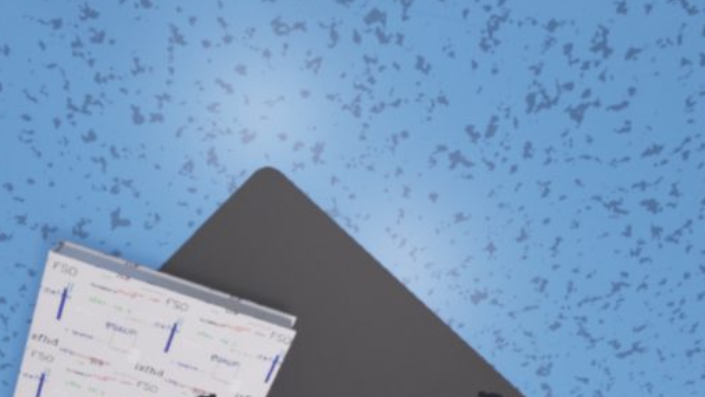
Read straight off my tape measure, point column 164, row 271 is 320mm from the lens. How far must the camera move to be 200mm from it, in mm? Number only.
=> 120
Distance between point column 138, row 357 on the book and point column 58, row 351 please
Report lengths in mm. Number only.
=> 54
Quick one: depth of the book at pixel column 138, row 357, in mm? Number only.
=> 322
